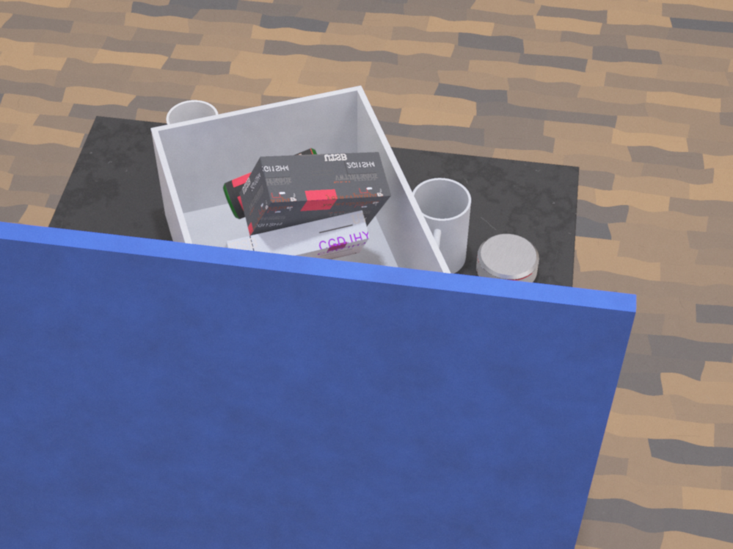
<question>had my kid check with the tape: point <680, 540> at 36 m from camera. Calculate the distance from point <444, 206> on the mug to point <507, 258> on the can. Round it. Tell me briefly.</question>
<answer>Roughly 0.1 m.</answer>
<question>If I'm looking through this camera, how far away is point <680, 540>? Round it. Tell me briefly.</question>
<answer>I think there's been a mix-up: it looks like 2.2 m, not 36 m.</answer>
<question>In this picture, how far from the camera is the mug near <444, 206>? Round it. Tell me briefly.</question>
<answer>Looks like 1.8 m.</answer>
